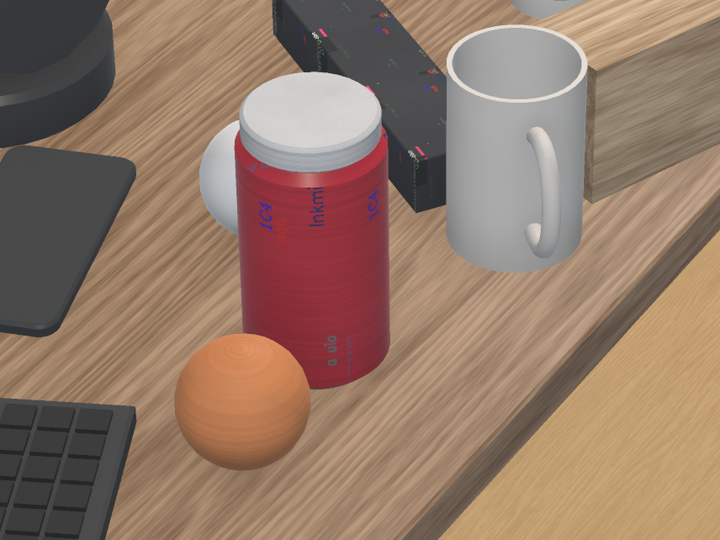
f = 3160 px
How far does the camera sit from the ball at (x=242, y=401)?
1.51 m

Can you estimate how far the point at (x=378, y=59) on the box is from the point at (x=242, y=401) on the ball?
0.33 m

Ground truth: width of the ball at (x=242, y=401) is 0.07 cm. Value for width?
I think there's been a mix-up: it looks like 0.07 m, not 0.07 cm.

